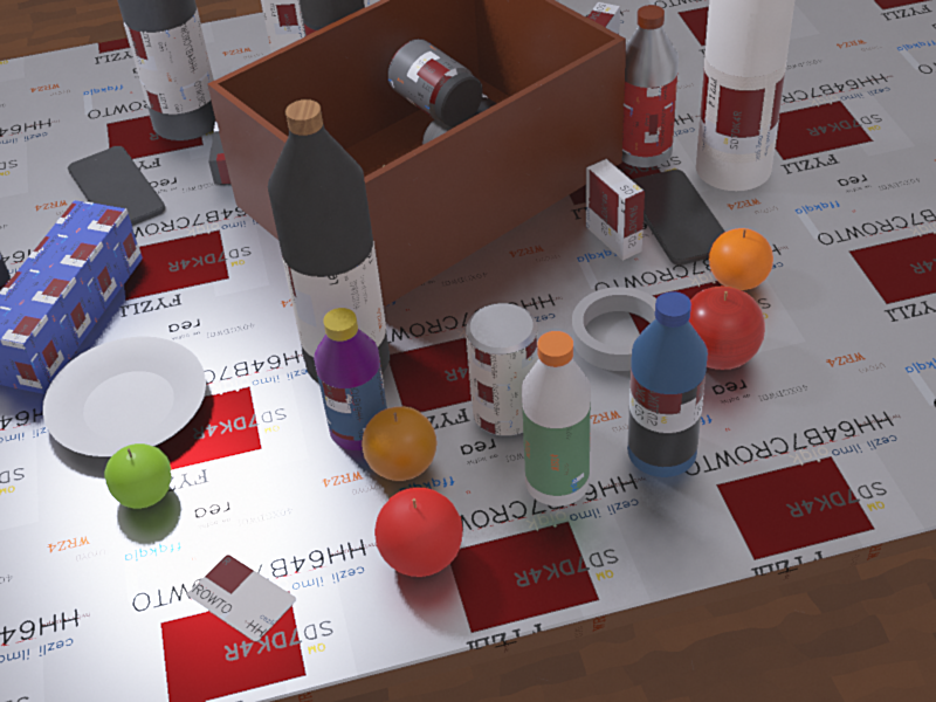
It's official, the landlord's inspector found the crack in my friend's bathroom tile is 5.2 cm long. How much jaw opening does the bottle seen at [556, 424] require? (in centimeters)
5.8 cm

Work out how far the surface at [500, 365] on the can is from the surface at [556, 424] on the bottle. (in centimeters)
9.7 cm

